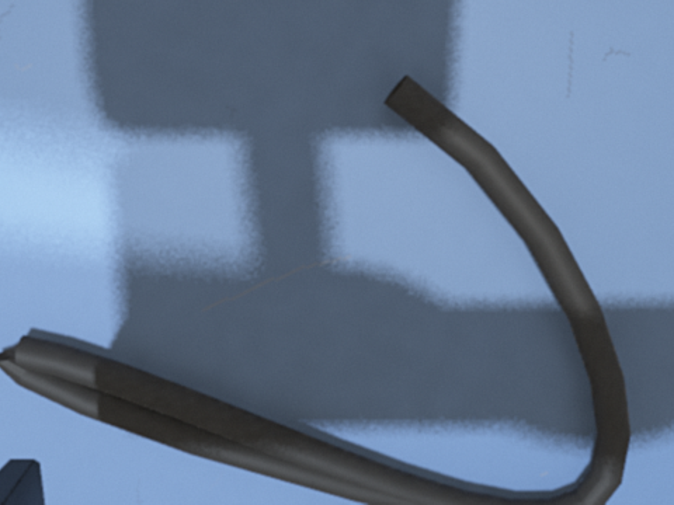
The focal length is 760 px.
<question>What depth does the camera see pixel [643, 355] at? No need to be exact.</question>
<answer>Its depth is about 15 centimetres.</answer>
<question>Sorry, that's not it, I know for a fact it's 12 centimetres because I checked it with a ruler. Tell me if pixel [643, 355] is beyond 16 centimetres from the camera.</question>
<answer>No</answer>
